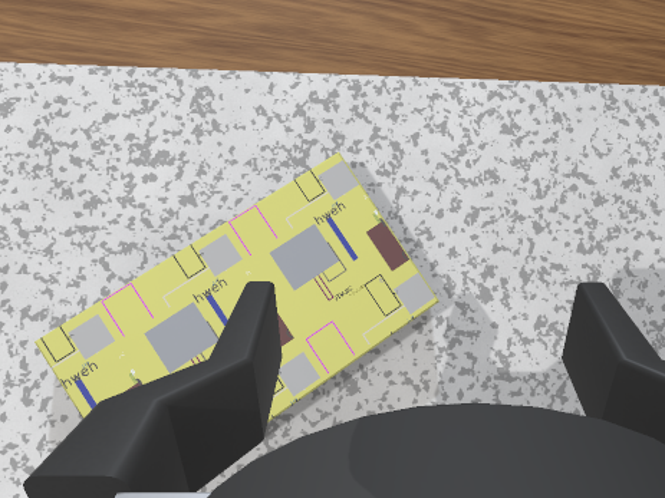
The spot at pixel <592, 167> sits 245 mm from the camera.
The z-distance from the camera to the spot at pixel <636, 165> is 246 mm.
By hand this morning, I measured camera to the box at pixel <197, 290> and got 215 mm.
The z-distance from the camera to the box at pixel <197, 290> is 215 mm.
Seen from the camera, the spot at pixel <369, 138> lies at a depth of 243 mm.
